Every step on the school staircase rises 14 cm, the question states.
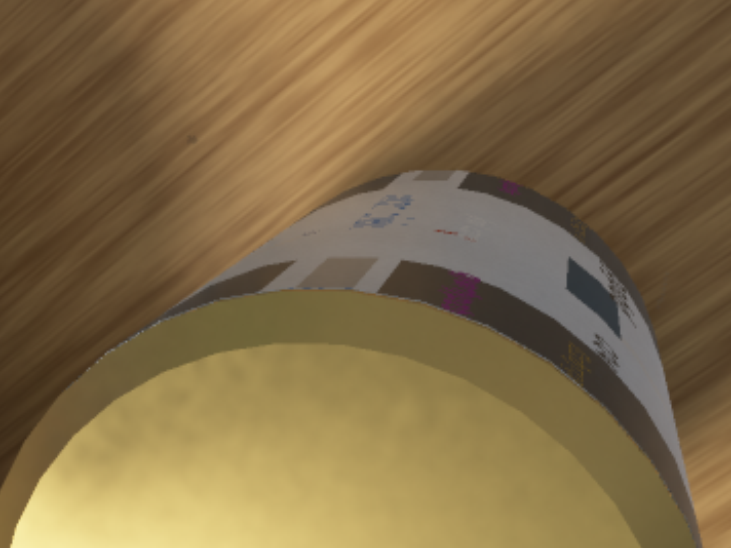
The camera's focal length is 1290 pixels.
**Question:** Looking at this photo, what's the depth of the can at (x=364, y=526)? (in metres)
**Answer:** 0.118 meters

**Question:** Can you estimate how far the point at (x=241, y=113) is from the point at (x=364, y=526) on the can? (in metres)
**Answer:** 0.121 meters

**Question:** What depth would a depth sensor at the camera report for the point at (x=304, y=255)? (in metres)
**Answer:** 0.14 meters

